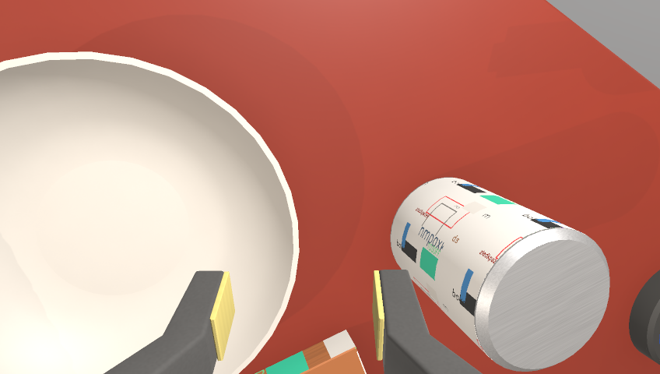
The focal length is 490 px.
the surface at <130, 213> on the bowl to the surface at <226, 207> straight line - 5.2 cm.
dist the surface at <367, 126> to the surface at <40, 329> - 21.5 cm.
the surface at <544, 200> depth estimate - 34.7 cm.
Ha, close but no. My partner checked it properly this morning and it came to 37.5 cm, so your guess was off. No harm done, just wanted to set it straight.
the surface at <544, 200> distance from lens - 37.5 cm.
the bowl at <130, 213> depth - 29.1 cm.
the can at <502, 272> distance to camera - 23.3 cm.
